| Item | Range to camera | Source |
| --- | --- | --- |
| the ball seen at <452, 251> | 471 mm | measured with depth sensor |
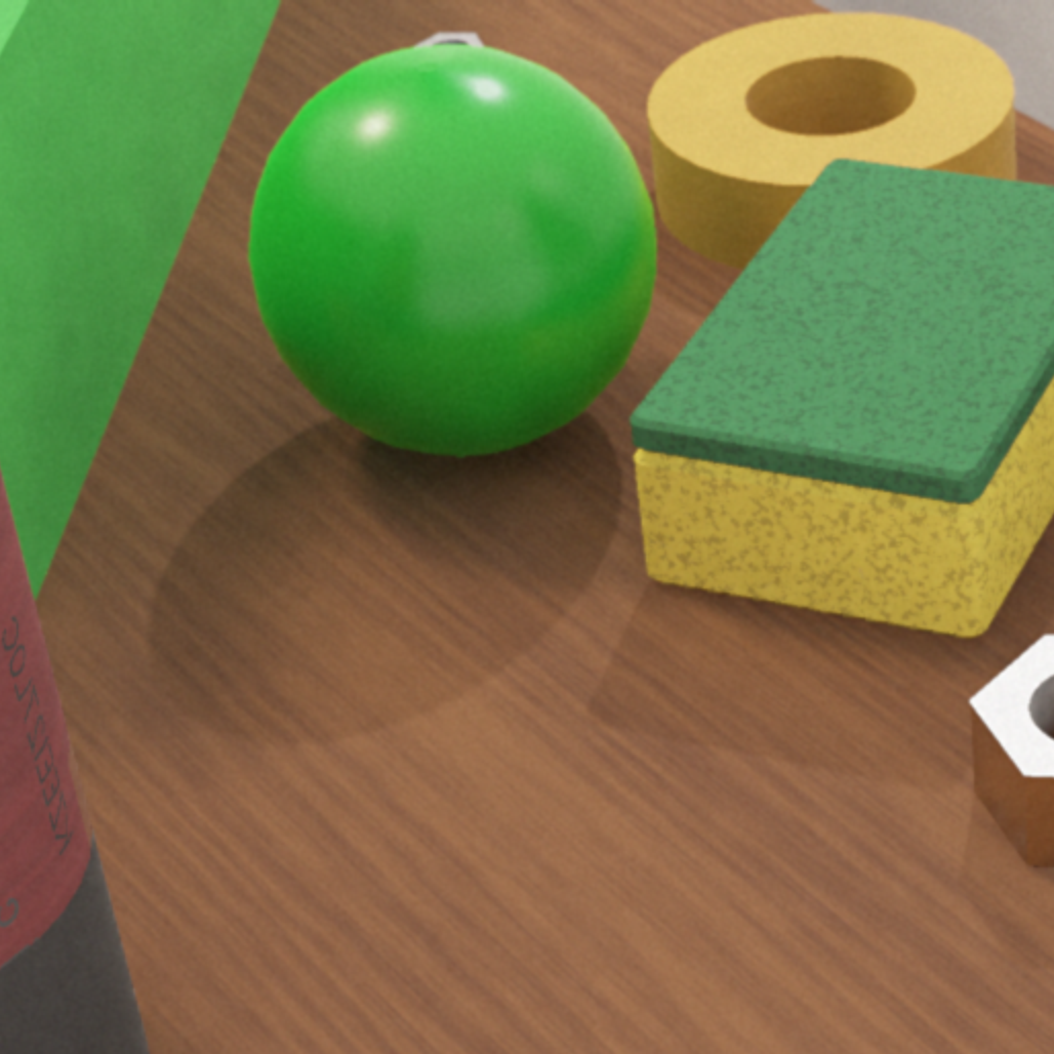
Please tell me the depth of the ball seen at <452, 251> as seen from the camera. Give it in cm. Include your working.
Distance ≈ 47.1 cm (given)
Answer: 47.1 cm
